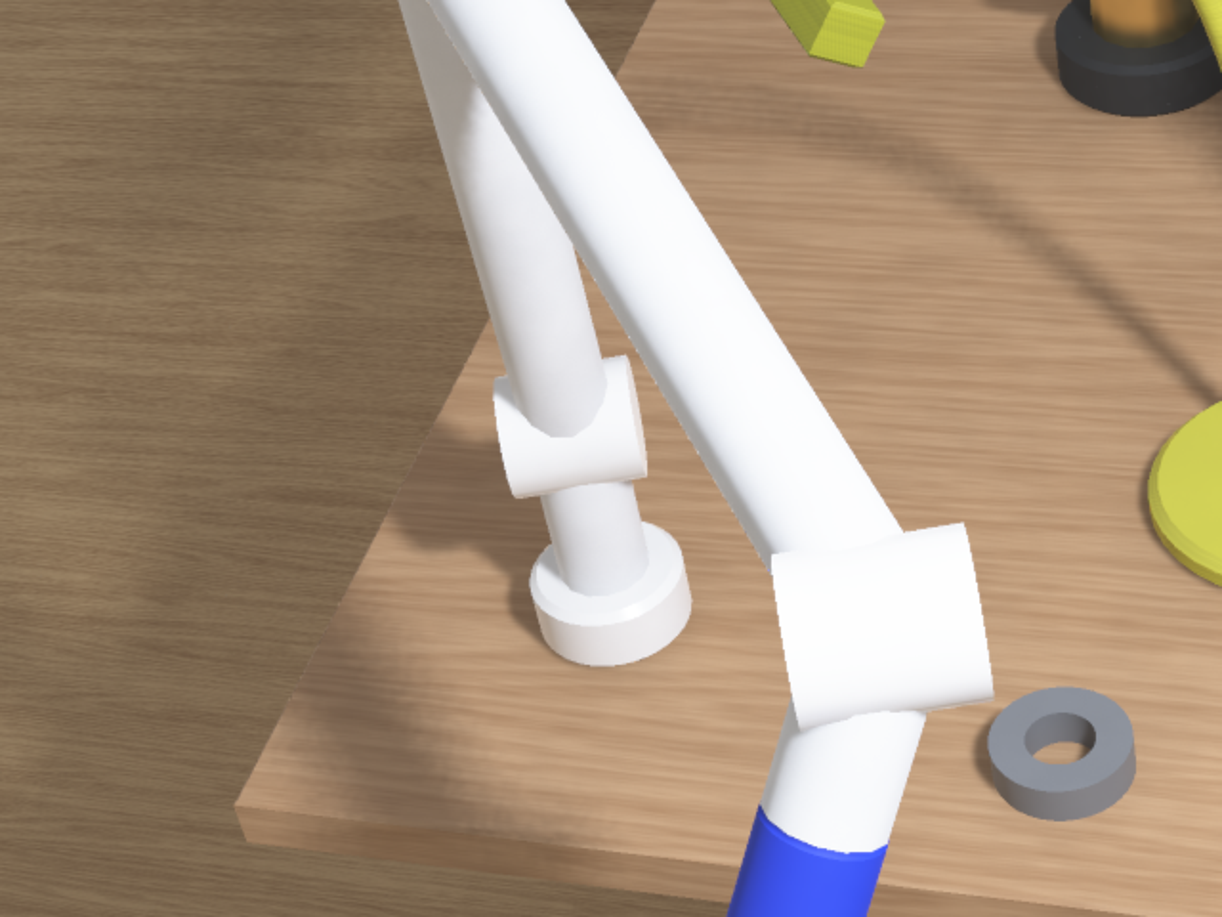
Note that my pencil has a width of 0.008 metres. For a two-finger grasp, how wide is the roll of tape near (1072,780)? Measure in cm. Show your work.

Distance ~ 142.0 cm
Edges: (990, 754), (1135, 754)
Size in pixels = 1135 - 990 = 145 px
Focal length ~ 3200 px
Real size = distance * size in pixels / focal length = 142.0 * 145 / 3200 = 6.4 cm
